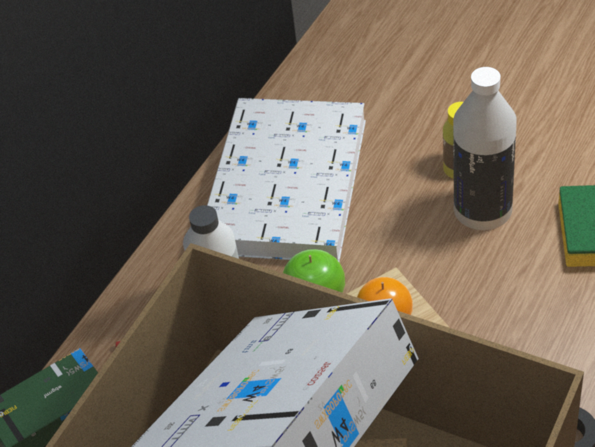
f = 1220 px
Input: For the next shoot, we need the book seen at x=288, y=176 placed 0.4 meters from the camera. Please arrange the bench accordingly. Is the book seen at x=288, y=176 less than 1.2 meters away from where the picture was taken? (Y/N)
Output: N
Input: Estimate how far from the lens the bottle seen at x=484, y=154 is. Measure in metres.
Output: 1.3 meters from the camera.
